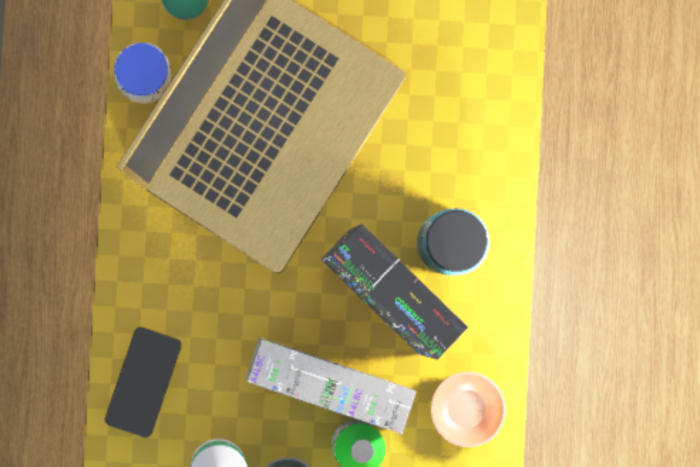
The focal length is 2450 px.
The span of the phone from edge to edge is 0.07 m.
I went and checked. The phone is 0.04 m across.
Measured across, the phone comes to 0.04 m.
